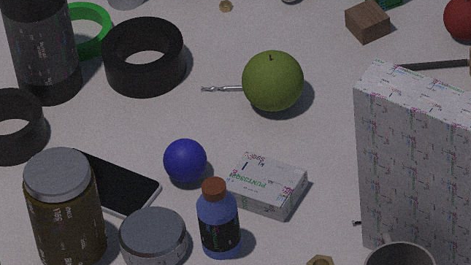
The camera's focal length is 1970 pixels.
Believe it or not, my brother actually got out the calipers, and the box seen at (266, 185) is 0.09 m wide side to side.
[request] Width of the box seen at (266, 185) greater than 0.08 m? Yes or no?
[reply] yes
